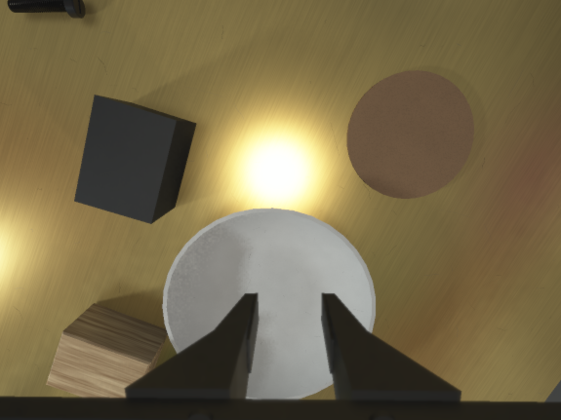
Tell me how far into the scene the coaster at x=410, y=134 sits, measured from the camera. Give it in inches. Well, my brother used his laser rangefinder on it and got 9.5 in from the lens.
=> 9.5 in
